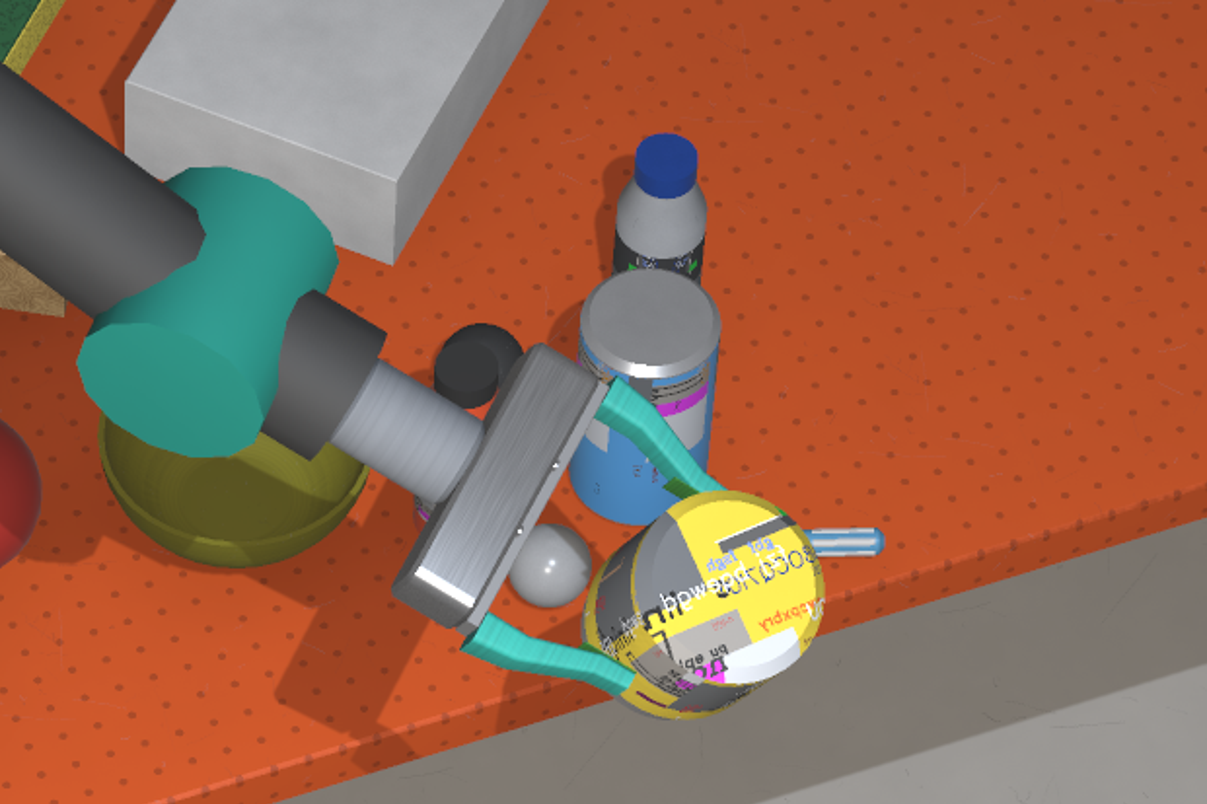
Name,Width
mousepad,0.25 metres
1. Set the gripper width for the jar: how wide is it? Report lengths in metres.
0.1
